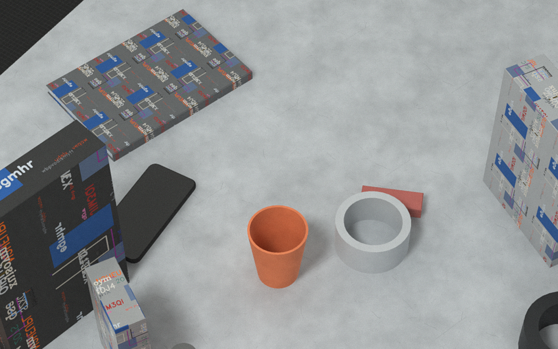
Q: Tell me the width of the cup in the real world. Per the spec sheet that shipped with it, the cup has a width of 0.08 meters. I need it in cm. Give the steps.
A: Physical size = 8.0 cm, as given
So the width is 8.0 cm.
